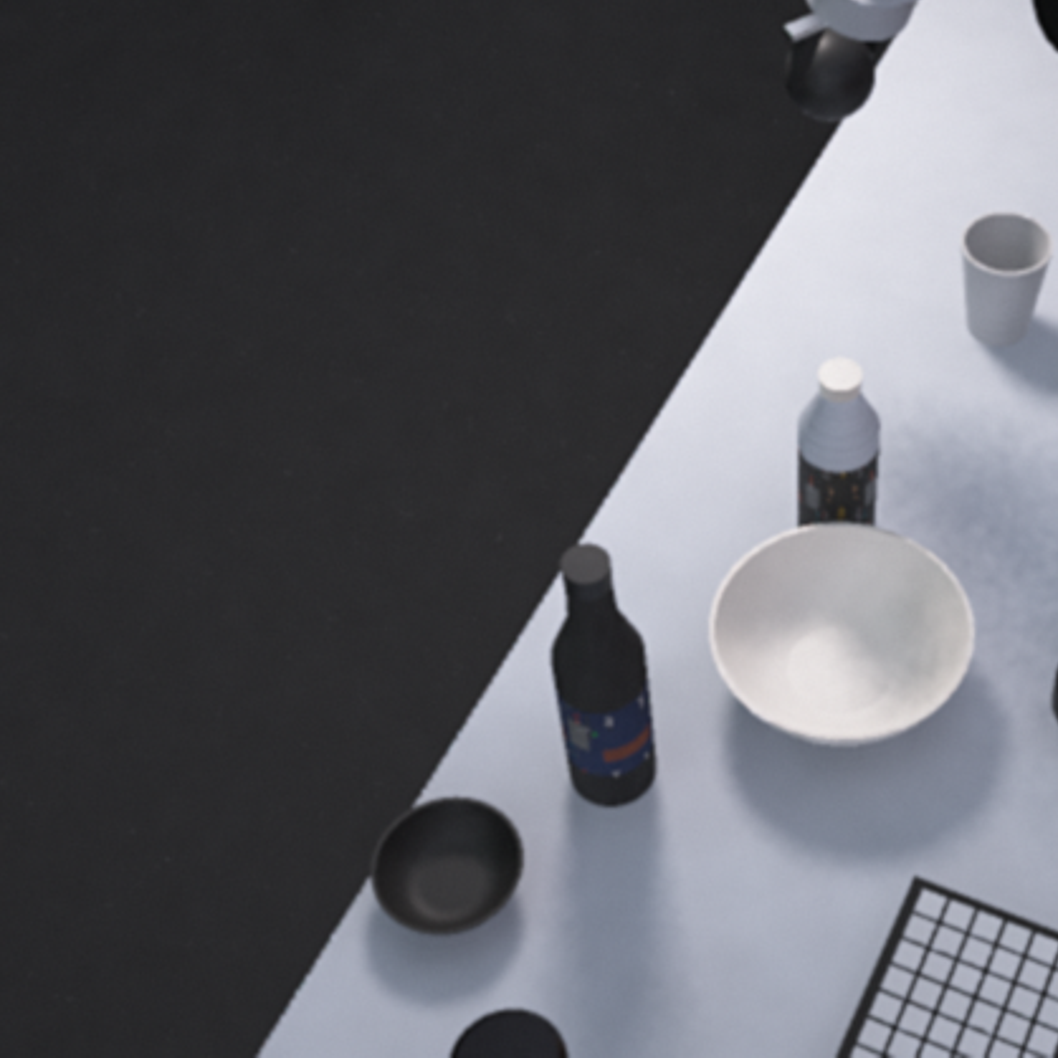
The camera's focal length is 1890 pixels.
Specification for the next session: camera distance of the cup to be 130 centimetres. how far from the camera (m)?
Maybe 1.5 meters.
